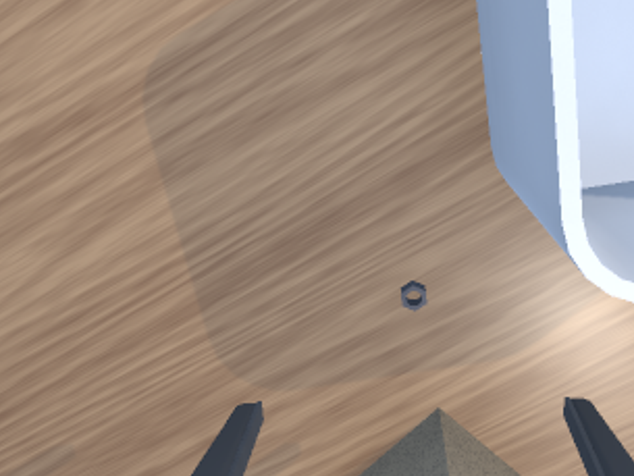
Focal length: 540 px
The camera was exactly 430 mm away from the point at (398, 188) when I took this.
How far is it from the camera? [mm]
430

